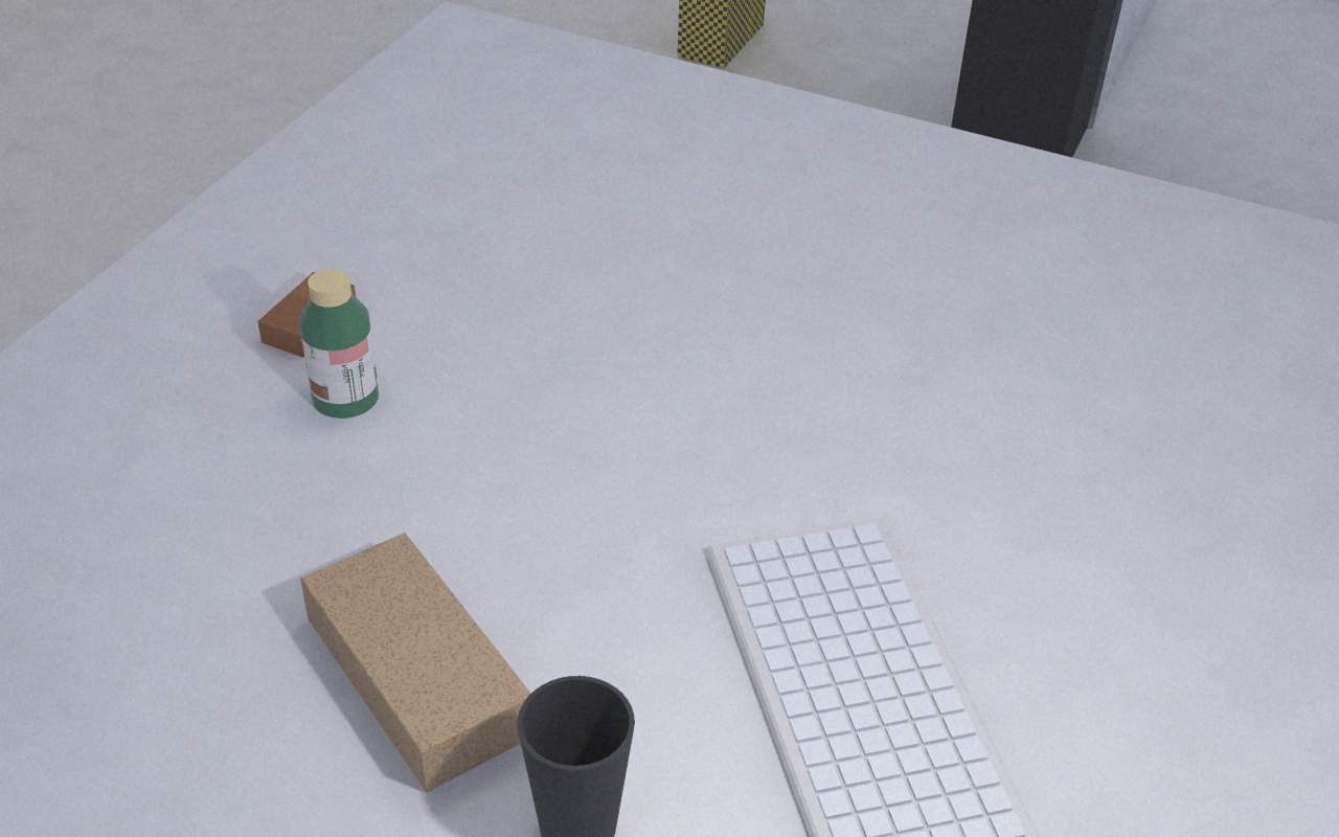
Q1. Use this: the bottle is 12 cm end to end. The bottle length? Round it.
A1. 12 cm

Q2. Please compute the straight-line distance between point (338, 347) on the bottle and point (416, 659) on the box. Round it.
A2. roughly 29 cm

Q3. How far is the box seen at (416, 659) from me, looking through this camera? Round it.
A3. roughly 99 cm

